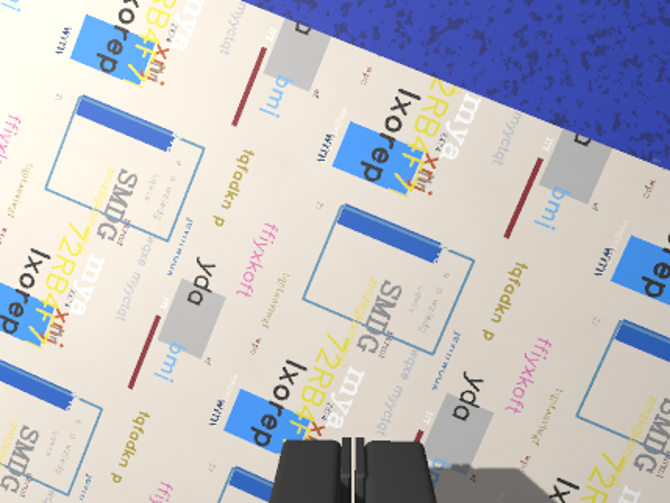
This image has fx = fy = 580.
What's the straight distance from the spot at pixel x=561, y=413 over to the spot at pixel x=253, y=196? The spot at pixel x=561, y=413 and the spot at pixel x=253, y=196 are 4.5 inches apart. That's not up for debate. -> 4.5 inches
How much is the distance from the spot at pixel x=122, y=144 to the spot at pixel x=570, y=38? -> 5.5 inches
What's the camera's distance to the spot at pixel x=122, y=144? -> 7.2 inches
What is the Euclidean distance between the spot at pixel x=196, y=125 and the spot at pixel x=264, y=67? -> 1.1 inches
